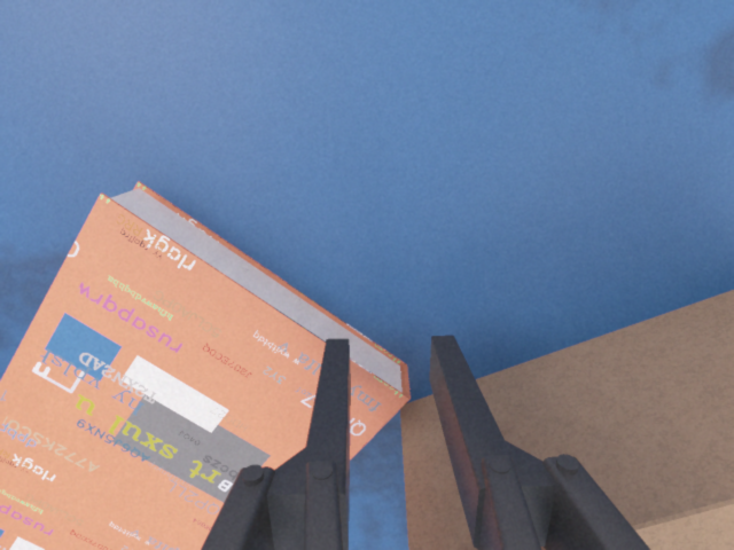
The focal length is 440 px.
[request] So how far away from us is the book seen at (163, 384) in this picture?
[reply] 174 mm.
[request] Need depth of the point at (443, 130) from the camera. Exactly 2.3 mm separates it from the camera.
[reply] About 160 mm, going by the photo. Is 2.3 mm a typo?
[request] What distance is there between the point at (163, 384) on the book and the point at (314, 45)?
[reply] 139 mm.
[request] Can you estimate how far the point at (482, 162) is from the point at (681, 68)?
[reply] 72 mm.
